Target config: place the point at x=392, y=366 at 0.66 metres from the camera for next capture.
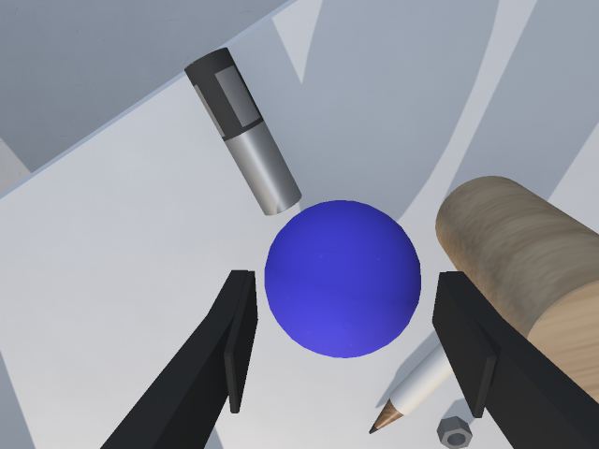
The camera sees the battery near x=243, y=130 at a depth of 0.147 metres.
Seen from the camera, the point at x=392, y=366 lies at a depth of 0.214 metres.
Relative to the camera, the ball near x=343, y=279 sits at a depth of 0.126 metres.
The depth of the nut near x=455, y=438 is 0.229 metres.
